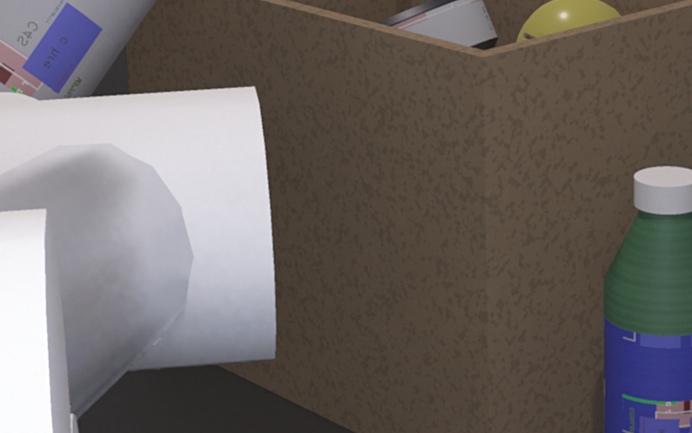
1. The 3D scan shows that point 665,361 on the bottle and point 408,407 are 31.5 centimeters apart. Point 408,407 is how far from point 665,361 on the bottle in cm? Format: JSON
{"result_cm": 31.5}
